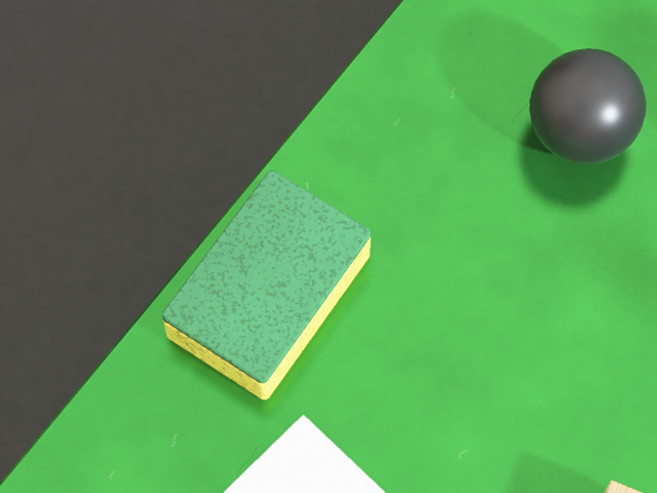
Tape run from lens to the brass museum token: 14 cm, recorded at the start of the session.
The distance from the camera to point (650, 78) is 109.8 cm.
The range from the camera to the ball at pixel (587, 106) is 102.1 cm.
